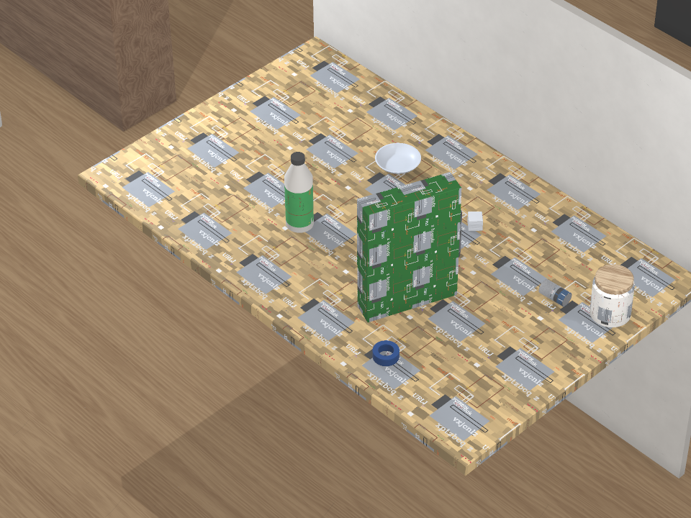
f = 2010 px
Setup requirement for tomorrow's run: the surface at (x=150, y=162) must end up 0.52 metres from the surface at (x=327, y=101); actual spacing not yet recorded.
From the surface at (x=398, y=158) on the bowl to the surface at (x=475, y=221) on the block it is 0.29 metres.
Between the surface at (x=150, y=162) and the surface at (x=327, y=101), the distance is 0.45 metres.
